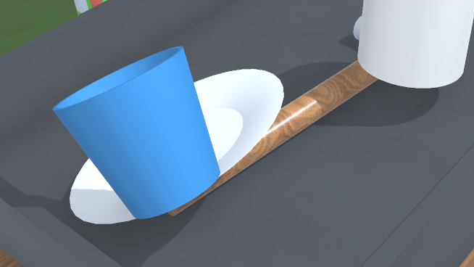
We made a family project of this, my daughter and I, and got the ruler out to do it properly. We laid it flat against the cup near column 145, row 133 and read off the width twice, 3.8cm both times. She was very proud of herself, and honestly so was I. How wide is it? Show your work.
Physical span ~ 3.8 cm, as given
There's nothing to calculate: the width is 3.8 cm.
